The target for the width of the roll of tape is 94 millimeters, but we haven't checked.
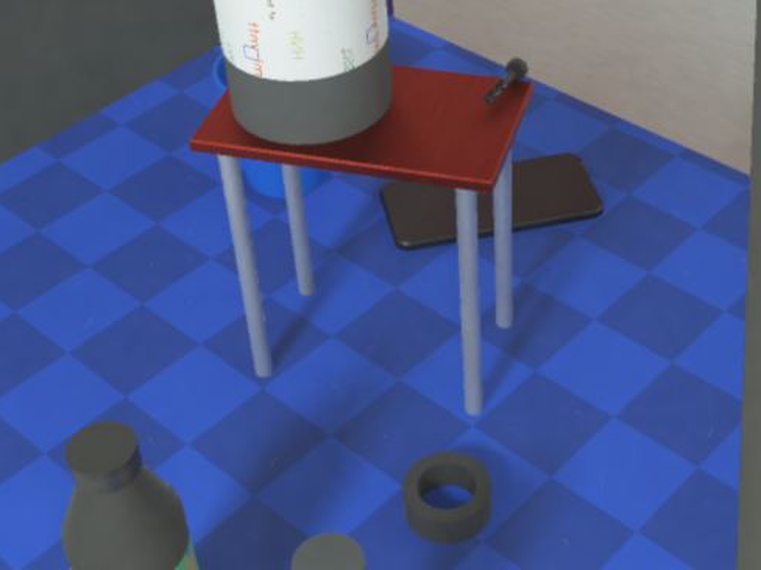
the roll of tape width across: 47 millimeters.
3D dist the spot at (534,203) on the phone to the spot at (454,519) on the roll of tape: 283 millimeters.
